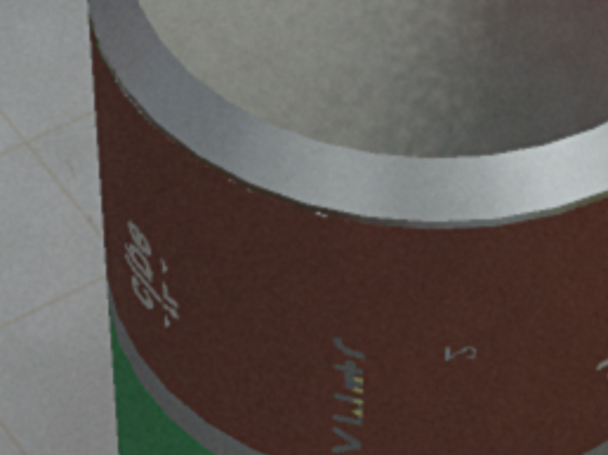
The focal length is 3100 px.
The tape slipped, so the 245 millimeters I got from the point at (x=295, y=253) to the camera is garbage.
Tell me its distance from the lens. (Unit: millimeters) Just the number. 285
